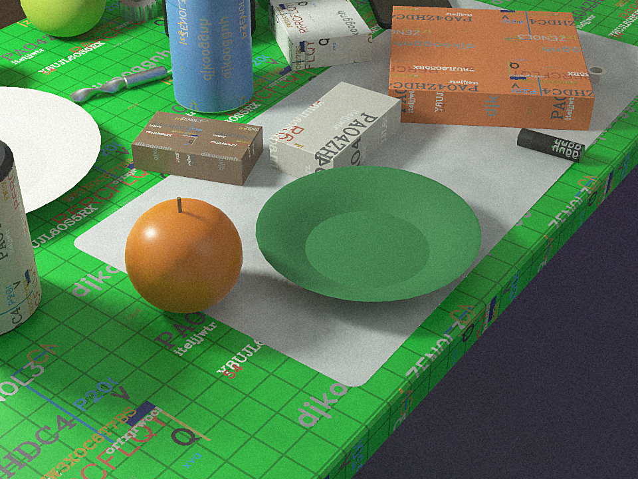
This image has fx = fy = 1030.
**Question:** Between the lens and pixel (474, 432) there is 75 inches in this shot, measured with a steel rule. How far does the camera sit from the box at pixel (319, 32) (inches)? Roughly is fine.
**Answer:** 43

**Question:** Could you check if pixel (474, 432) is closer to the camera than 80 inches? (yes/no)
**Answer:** yes

